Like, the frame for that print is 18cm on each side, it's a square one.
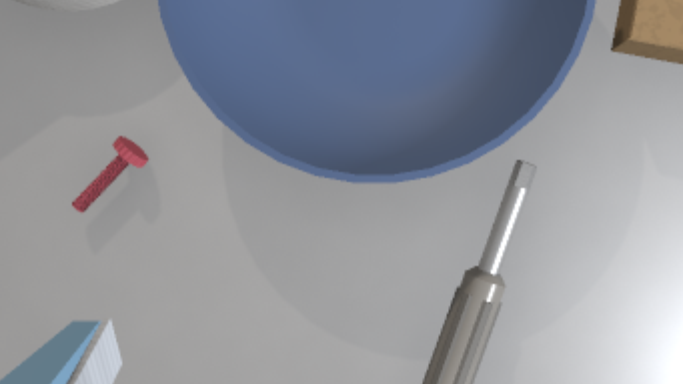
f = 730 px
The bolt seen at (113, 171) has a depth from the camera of 29.6cm.
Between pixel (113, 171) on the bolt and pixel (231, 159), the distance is 4.6cm.
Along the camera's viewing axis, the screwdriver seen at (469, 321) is 27.2cm out.
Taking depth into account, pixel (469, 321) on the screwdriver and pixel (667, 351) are 8.2cm apart.
